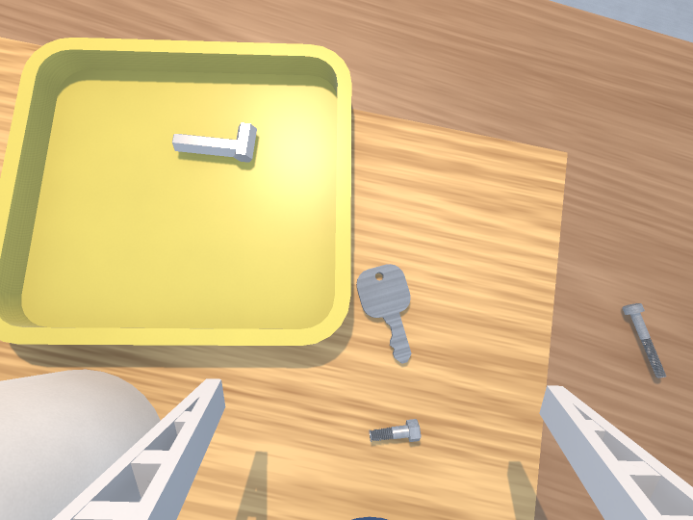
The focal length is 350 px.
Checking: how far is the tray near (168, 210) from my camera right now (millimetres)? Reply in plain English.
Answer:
Around 168 mm.
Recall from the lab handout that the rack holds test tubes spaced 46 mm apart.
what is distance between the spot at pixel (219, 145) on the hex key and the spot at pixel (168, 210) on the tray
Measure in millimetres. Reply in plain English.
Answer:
roughly 39 mm
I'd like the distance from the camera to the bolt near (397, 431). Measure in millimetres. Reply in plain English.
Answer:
Depth: 150 mm.
